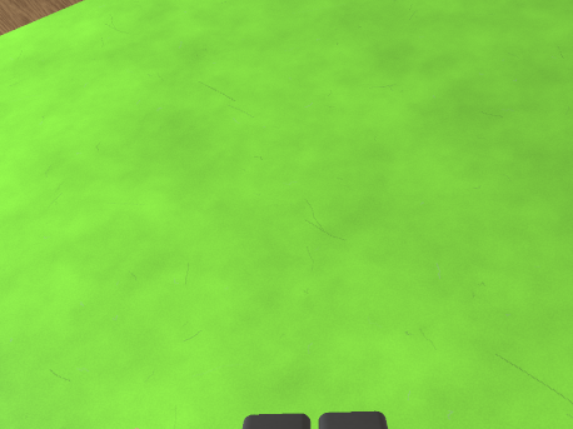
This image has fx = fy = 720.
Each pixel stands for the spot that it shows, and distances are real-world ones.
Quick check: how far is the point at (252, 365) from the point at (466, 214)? Around 138 millimeters, point to point.
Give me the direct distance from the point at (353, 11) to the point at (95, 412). Approximately 340 millimeters.
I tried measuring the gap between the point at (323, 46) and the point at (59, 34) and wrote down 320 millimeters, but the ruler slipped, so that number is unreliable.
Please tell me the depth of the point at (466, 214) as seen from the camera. Estimated at 377 millimeters.
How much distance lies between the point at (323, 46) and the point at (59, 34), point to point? Approximately 217 millimeters.
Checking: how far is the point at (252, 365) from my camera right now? I'd estimate 335 millimeters.
